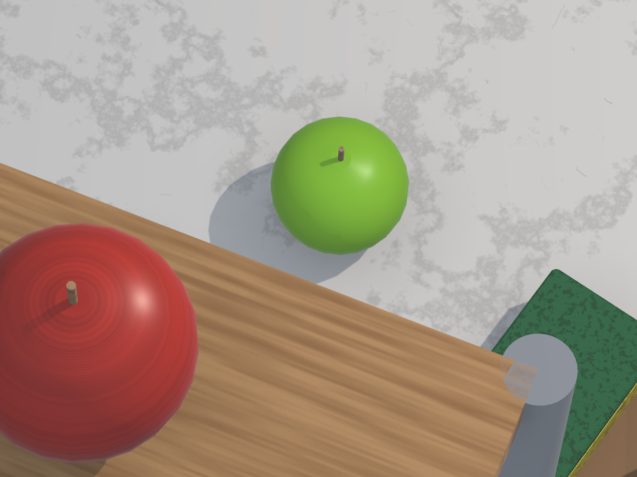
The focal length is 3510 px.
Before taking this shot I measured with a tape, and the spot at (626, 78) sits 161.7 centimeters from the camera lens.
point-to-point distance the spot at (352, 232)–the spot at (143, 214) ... 10.5 centimeters
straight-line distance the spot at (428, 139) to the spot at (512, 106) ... 4.2 centimeters
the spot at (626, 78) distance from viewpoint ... 161.7 centimeters
